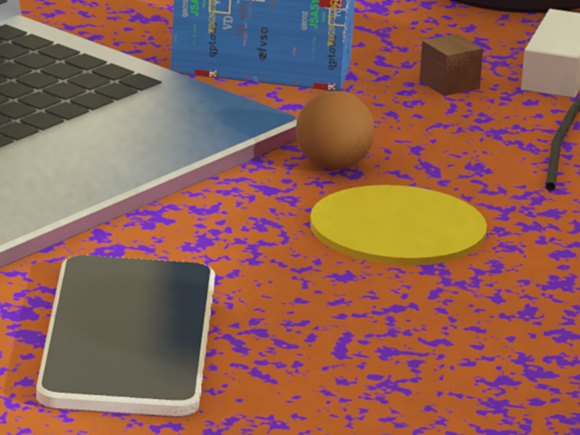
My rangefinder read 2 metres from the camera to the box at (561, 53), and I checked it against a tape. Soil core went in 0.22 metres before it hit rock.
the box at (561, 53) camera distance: 2 metres
